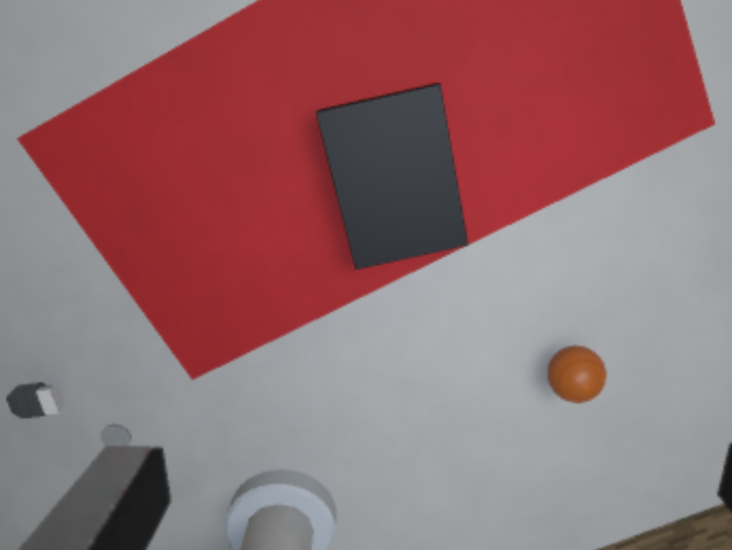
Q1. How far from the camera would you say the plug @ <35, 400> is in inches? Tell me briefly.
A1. 17.3 inches from the camera.

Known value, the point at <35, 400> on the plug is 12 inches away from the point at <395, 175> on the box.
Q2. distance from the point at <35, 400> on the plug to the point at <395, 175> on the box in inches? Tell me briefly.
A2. It comes to 12 inches.

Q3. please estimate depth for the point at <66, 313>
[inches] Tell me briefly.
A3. 16.7 inches.

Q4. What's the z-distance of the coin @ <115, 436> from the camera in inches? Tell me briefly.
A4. Depth: 17.8 inches.

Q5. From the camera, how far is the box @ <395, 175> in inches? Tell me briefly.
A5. The camera is 14 inches from the box @ <395, 175>.

